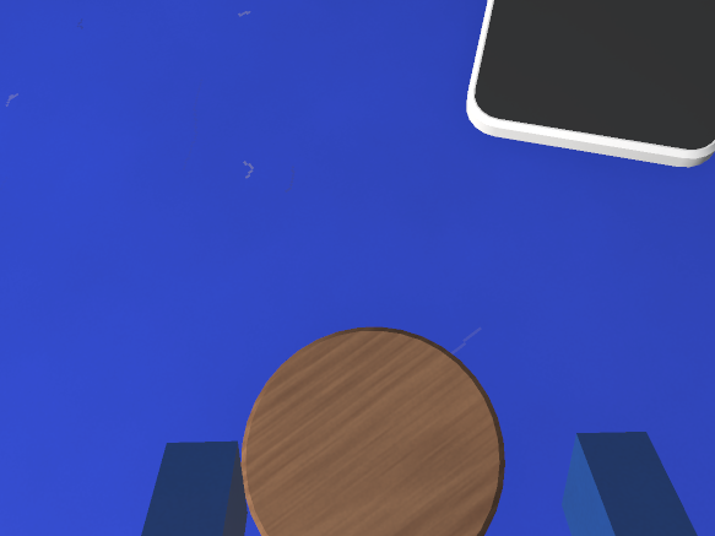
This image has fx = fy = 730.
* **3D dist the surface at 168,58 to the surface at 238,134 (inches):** 1.5
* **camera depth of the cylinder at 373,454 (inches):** 5.9
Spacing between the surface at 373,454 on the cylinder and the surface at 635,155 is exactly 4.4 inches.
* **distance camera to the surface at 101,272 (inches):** 7.9
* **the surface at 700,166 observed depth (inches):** 7.8
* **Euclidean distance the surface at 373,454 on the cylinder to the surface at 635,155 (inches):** 4.4
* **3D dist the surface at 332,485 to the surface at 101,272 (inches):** 3.8
